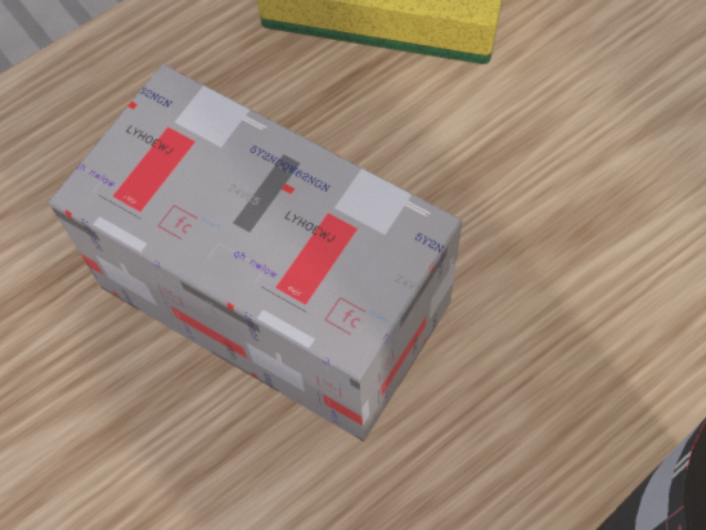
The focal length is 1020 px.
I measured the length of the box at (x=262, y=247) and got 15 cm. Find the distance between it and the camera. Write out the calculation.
Real span = 15.0 cm (given)
Endpoints: (95, 144), (427, 339)
Span in the image = sqrt((427 - 95)^2 + (339 - 144)^2) = 385 px
Depth = focal length * real span / span in the image = 1020 * 15.0 / 385 = 39.7 cm
